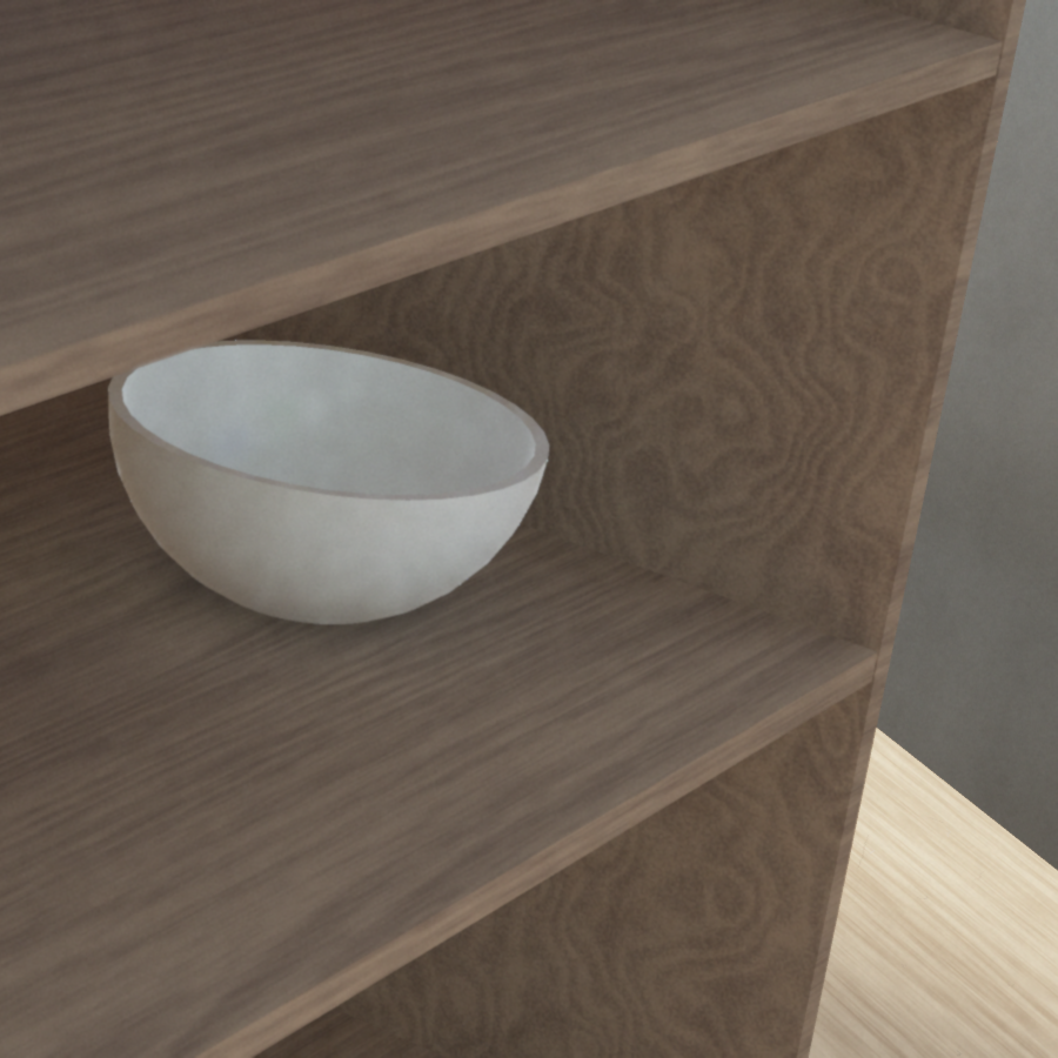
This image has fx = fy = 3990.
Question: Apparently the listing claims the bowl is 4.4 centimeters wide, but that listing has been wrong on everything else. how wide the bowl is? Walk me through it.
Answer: Depth ≈ 83.2 cm
Edge pixels: (115, 452), (522, 516)
Size in the image = sqrt((522 - 115)^2 + (516 - 452)^2) = 412 px
True size = depth * size in the image / focal length = 83.2 * 412 / 3990 = 8.6 cm
